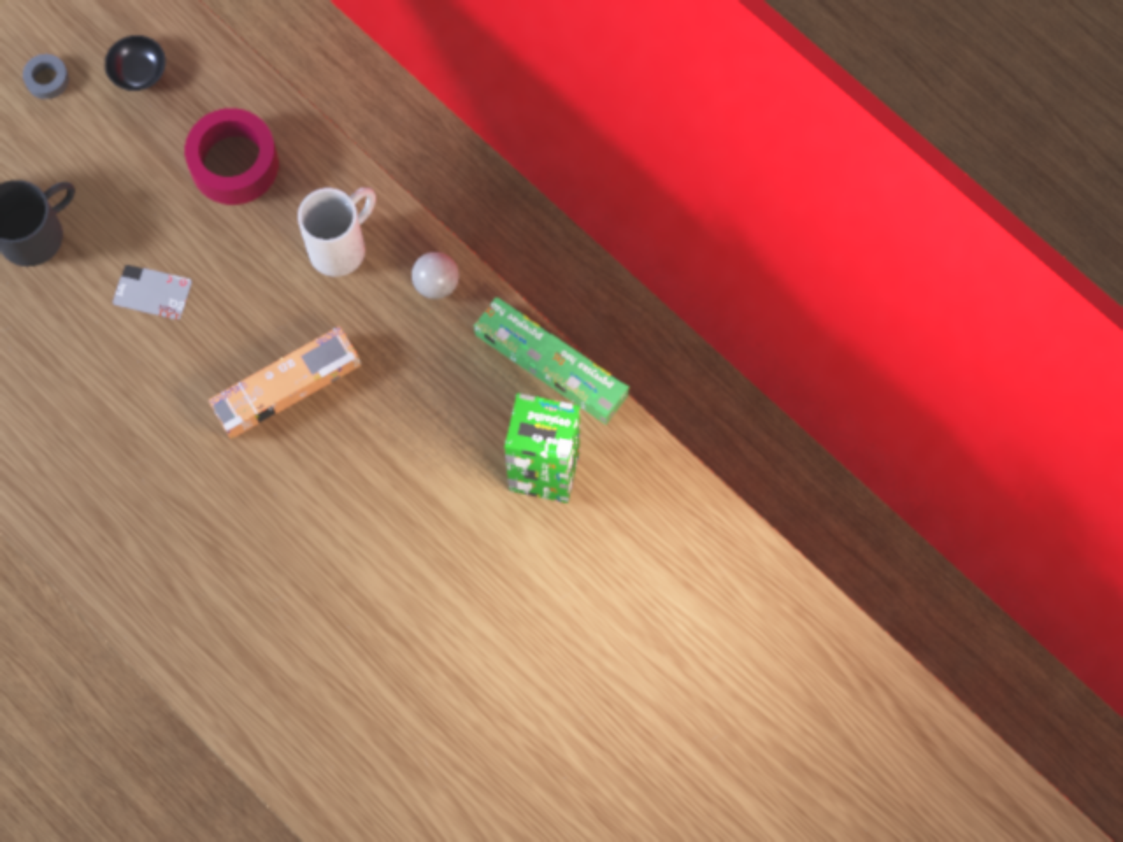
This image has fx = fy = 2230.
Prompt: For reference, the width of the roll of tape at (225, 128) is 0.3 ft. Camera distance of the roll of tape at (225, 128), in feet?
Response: ~7.9 ft

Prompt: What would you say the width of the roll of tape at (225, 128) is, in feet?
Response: 0.3 ft

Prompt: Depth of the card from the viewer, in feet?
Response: ~7.8 ft

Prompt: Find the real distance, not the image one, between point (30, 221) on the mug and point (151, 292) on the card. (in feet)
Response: ~0.5 ft

